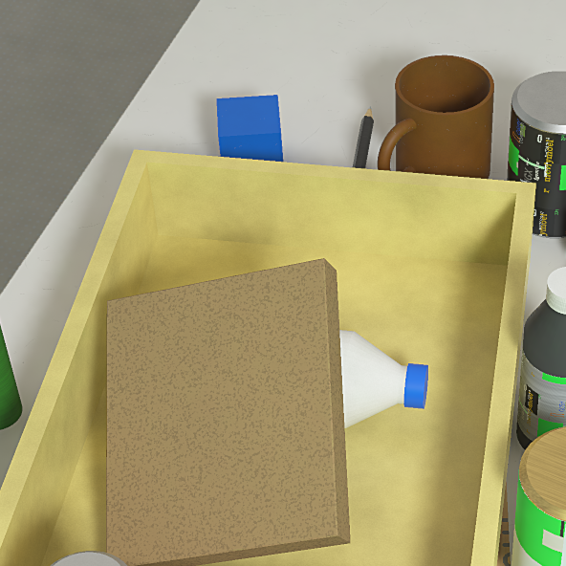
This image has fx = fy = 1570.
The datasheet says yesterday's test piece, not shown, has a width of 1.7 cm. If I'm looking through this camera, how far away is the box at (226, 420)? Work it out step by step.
Real size ≈ 15.7 cm
Edge pixels: (106, 422), (343, 410)
Apparent size = √((343 - 106)² + (422 - 410)²) = 237 px
Depth = focal length × real size / apparent size = 1570 × 15.7 / 237 = 104.0 cm
